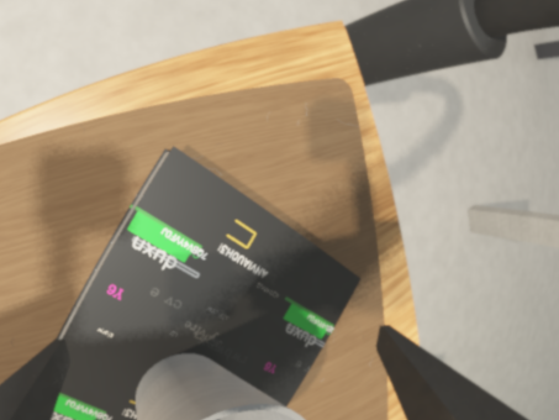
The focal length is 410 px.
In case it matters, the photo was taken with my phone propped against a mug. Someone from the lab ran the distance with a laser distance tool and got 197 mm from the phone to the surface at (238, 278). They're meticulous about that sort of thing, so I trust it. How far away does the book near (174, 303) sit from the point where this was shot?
Around 182 mm

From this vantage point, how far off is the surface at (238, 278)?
197 mm

